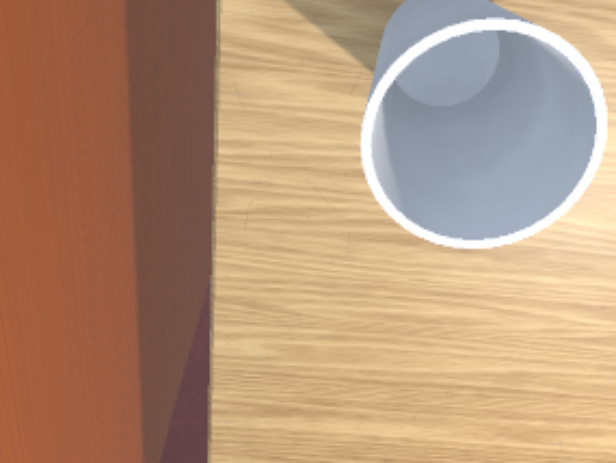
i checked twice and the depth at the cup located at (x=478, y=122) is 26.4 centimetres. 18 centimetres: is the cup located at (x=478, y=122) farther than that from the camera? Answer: Yes
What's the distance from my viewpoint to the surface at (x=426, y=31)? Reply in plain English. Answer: The camera is 19 centimetres from the surface at (x=426, y=31).
